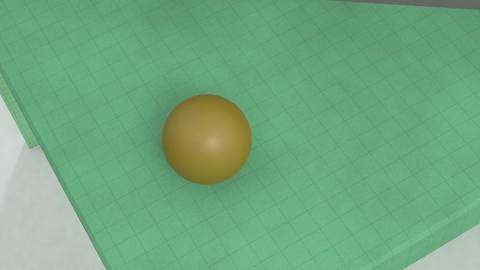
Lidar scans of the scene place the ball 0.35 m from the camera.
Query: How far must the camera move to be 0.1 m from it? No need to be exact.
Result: Going by the figure you gave, it's 0.25 m.
